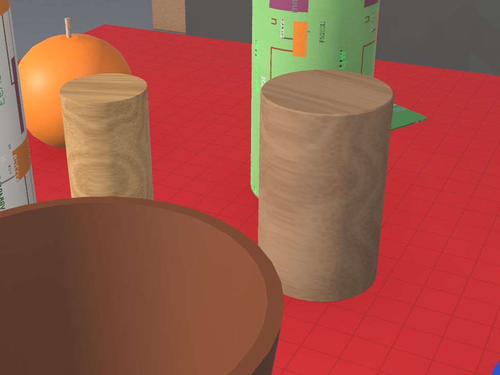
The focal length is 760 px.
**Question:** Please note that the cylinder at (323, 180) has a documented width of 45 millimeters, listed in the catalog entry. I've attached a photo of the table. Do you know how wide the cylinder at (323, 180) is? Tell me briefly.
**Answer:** 45 millimeters wide.

